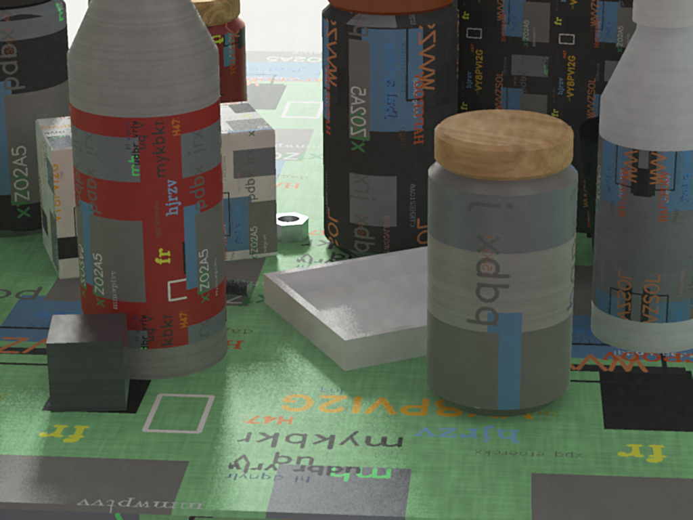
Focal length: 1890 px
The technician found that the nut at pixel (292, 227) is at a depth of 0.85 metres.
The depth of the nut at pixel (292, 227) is 0.85 metres.
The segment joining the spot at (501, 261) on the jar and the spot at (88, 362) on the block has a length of 0.15 metres.
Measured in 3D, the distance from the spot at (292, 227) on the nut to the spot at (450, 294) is 0.2 metres.
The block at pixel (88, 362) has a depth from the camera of 0.68 metres.
